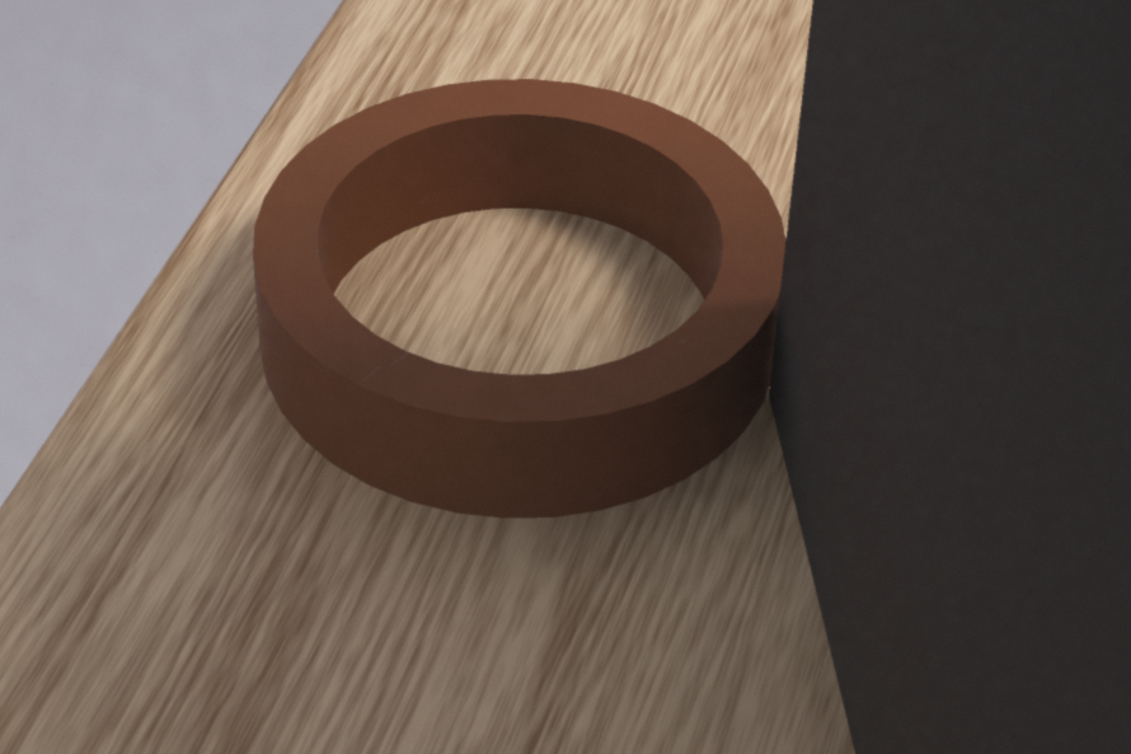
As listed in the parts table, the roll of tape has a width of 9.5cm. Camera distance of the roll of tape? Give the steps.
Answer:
Physical size = 9.5 cm (given)
Endpoints: (257, 298), (778, 298)
Size in pixels = 778 - 257 = 521 px
Focal length ≈ 2460 px
Distance from the camera = focal length * physical size / size in pixels = 2460 * 9.5 / 521 = 44.9 cm
